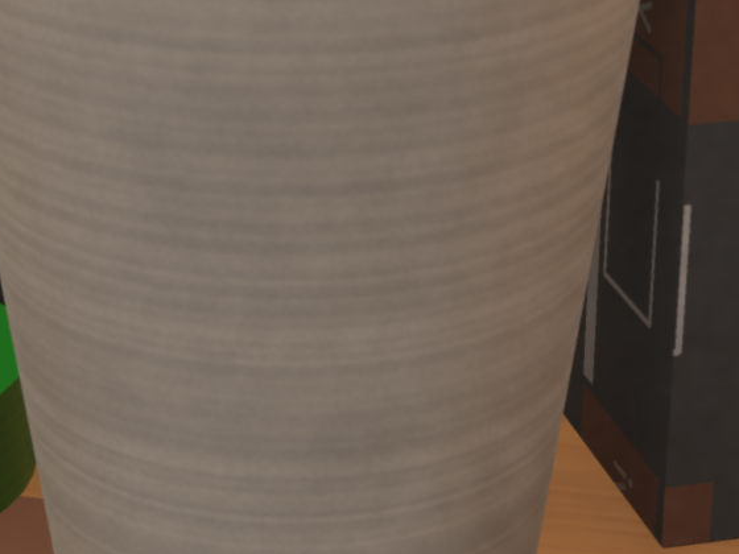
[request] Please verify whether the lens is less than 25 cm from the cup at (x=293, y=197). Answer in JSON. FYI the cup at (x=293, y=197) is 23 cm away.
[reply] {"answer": true}
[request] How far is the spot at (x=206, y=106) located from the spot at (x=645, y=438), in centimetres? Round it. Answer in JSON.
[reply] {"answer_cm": 9}
